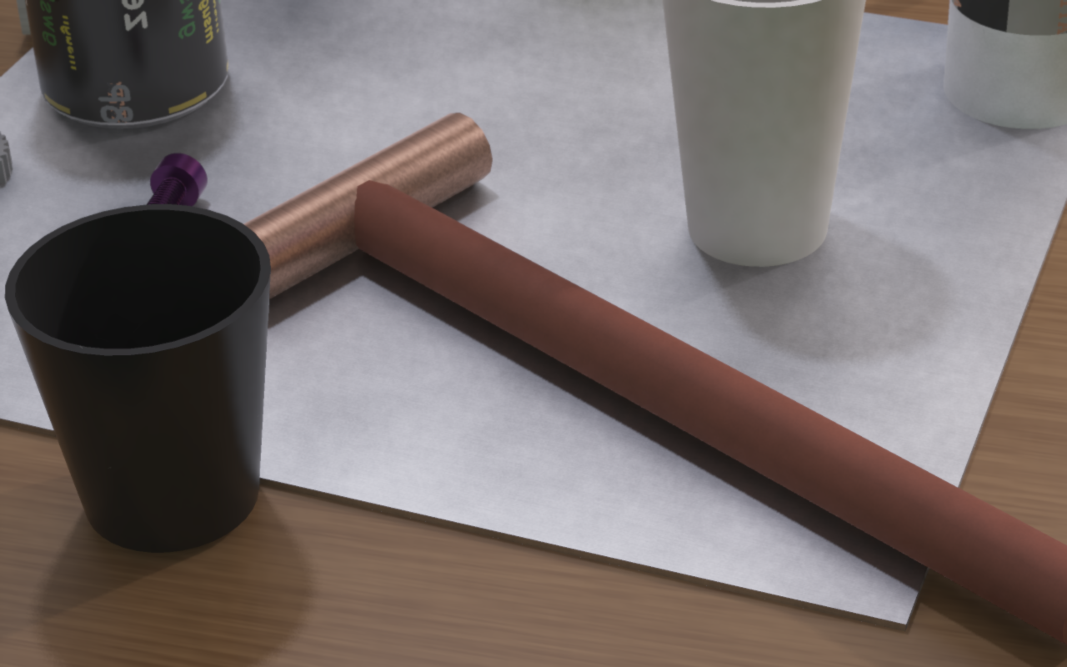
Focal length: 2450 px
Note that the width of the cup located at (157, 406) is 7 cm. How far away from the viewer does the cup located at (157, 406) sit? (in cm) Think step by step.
Real size = 7.0 cm (as stated)
Edges: (49, 416), (266, 334)
Apparent size = √((266 - 49)² + (416 - 334)²) = 232 px
Depth = focal length · real size / apparent size = 2450 · 7.0 / 232 = 73.9 cm
